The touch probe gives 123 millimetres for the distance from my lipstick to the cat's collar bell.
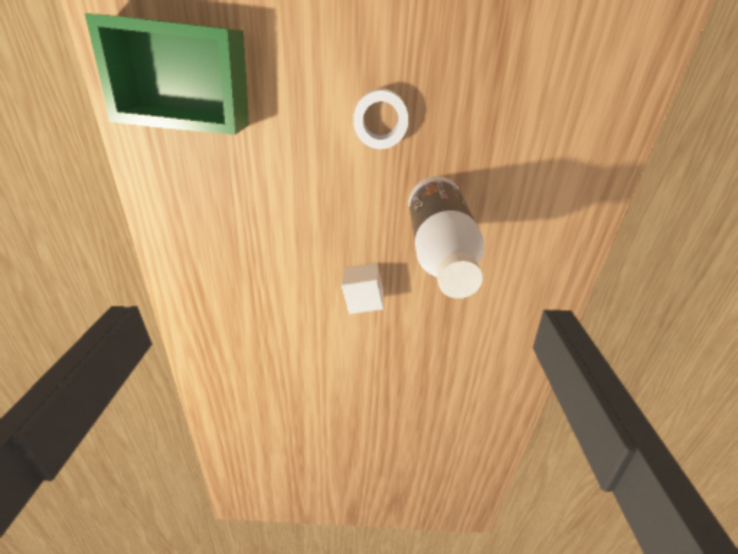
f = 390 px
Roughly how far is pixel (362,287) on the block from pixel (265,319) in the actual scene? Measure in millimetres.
148
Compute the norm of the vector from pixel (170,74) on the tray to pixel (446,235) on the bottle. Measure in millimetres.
278
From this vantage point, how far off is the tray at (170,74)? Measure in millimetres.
340
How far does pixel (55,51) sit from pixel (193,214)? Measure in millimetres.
1013
